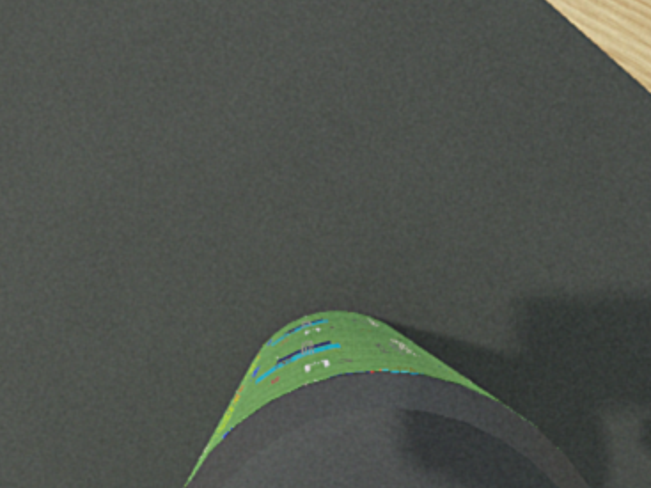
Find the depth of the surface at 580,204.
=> Roughly 20.3 cm.
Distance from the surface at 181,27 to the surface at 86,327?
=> Roughly 11.6 cm.
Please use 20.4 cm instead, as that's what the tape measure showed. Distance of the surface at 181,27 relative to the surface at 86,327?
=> 20.4 cm.
